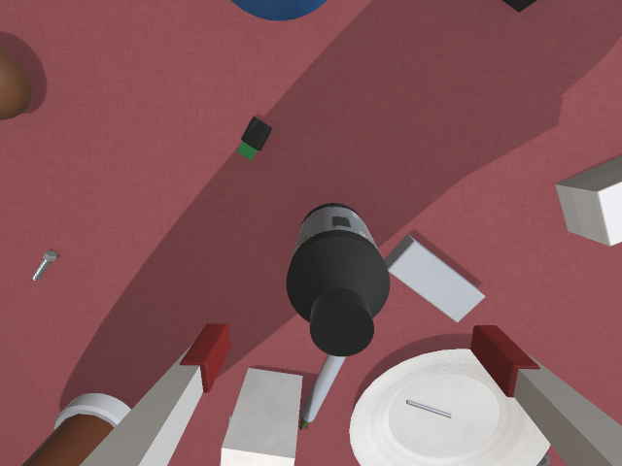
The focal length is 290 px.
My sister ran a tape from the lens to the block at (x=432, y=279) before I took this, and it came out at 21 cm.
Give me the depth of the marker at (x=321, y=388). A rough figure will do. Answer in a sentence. The camera is 25 cm from the marker at (x=321, y=388).
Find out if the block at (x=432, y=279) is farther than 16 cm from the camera yes
